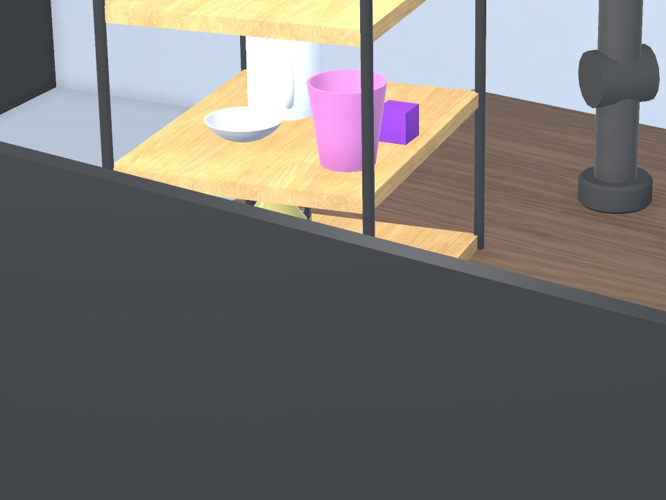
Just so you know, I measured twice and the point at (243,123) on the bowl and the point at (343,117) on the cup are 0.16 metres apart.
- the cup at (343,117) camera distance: 1.88 metres
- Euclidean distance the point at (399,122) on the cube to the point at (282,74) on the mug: 0.13 metres
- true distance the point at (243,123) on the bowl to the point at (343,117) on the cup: 0.16 metres
